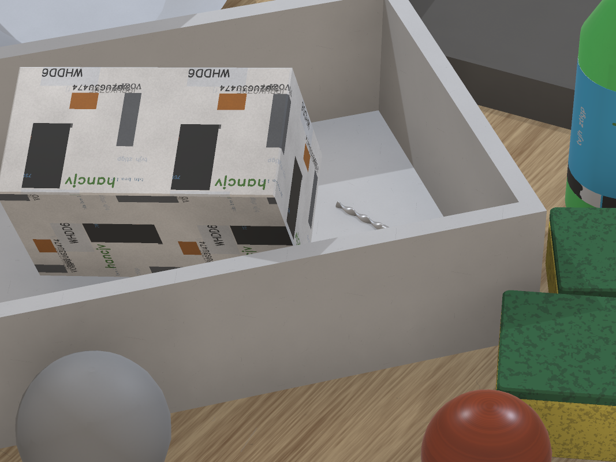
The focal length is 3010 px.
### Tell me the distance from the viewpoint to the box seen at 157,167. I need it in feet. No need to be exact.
4 feet

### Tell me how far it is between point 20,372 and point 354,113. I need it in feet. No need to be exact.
1 foot

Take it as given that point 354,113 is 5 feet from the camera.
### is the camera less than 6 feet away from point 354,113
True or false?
true

